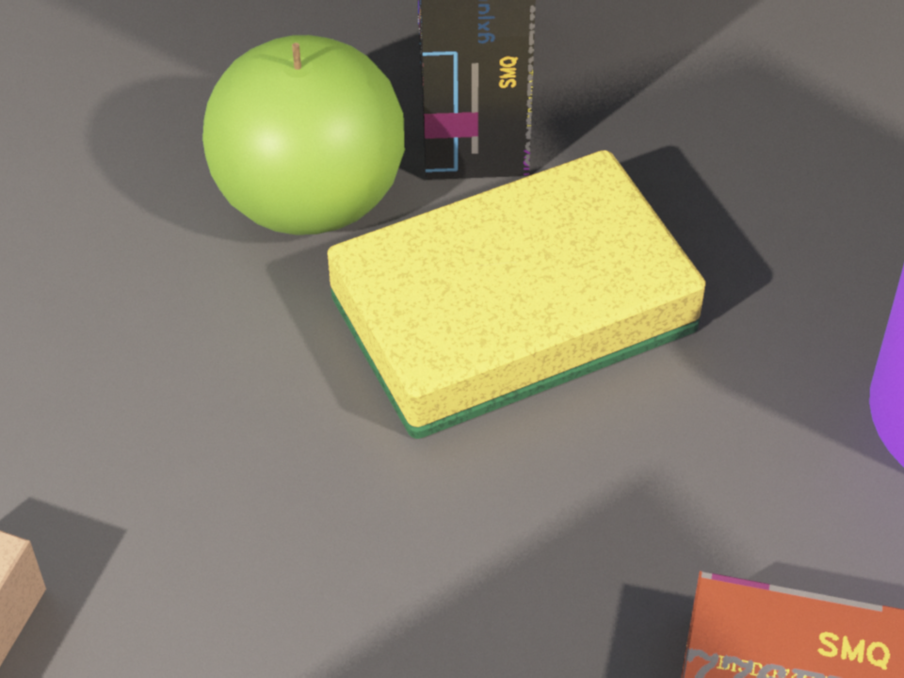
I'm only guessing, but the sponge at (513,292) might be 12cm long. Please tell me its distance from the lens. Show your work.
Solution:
True span ≈ 11.3 cm
Edges: (360, 348), (667, 229)
Span in pixels = √((667 - 360)² + (348 - 229)²) = 329 px
Focal length ≈ 1910 px
Distance = focal length × true span / span in pixels = 1910 × 11.3 / 329 = 65.6 cm
